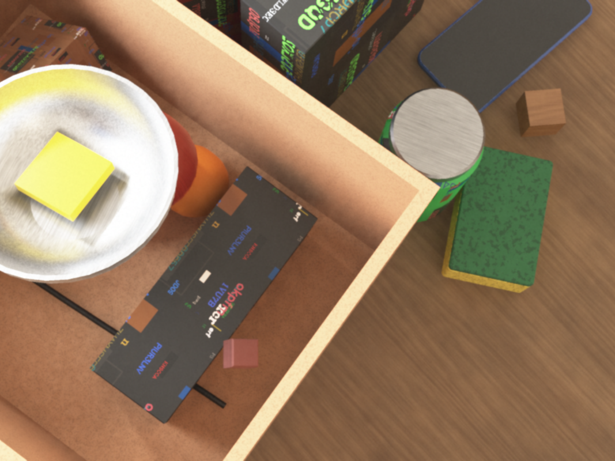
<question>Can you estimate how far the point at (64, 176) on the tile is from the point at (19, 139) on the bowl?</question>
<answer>4.7 cm.</answer>
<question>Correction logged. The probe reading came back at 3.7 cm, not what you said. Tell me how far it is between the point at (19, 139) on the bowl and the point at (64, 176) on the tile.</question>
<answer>3.7 cm.</answer>
